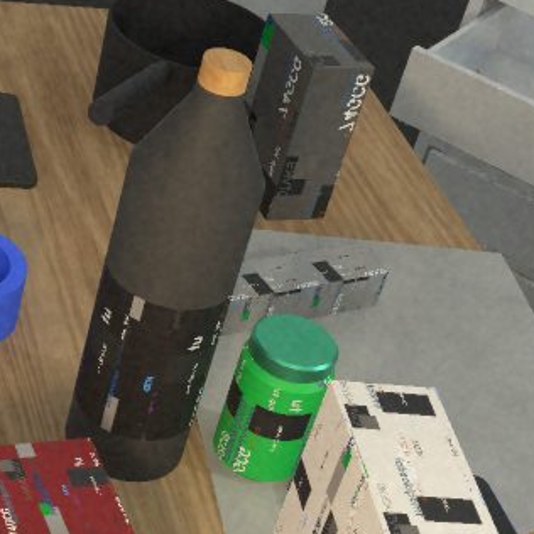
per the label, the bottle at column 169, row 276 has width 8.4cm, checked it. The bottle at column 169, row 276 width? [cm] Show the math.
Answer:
Physical span = 8.4 cm (as stated)
Answer: 8.4 cm
